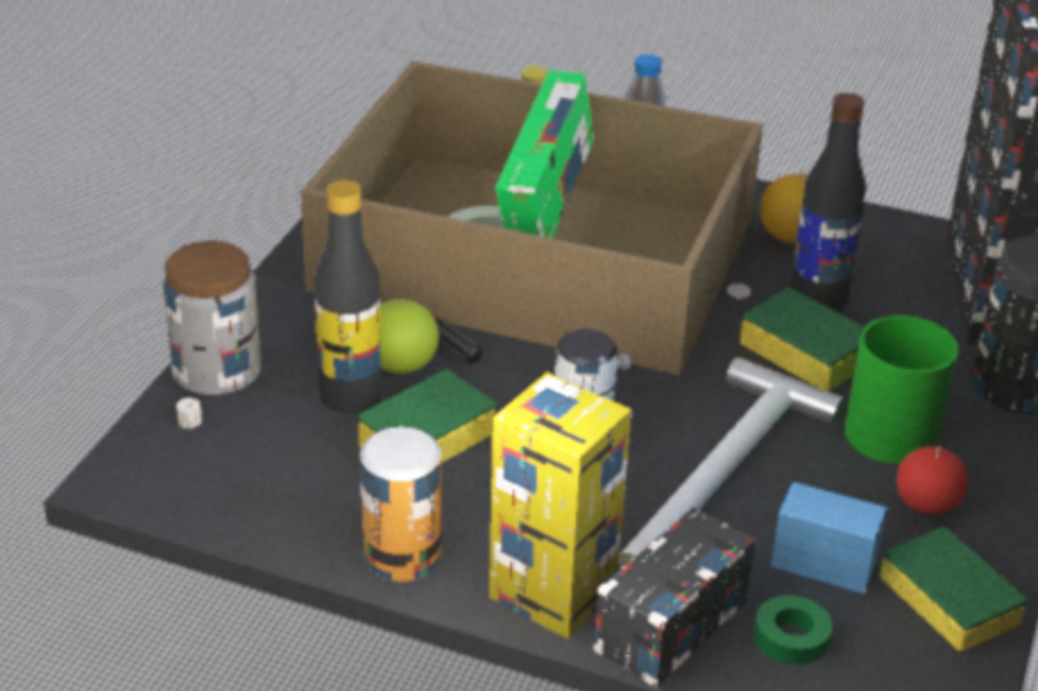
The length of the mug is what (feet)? 0.4 ft
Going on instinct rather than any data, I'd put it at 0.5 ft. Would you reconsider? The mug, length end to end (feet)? 0.4 ft
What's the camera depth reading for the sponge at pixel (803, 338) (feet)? 5.8 ft
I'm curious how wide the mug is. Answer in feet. 0.3 ft
